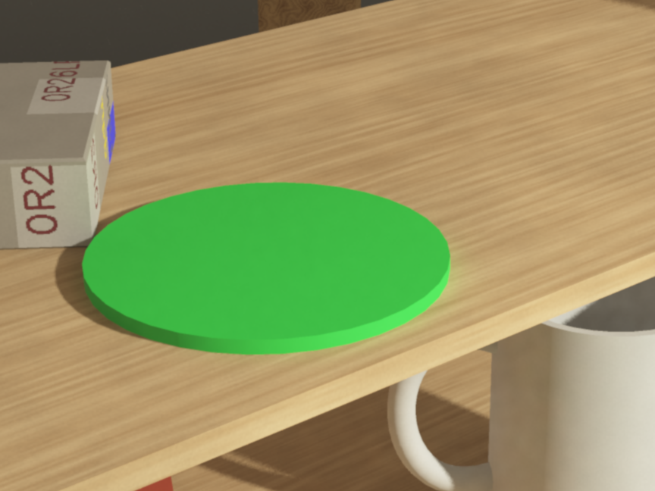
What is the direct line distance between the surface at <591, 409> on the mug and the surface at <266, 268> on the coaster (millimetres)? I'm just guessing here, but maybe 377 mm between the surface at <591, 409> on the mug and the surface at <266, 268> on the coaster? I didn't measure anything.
approx. 156 mm
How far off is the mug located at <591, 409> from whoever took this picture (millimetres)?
approx. 527 mm
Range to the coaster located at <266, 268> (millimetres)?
approx. 418 mm
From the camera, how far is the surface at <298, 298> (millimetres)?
approx. 403 mm
